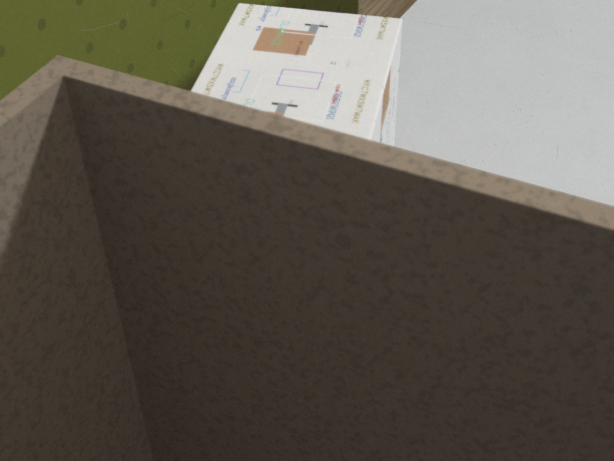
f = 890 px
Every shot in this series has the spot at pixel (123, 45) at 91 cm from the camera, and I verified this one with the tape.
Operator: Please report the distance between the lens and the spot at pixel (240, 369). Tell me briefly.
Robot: Depth: 31.6 cm.
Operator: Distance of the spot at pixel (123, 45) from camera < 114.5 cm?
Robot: Yes.
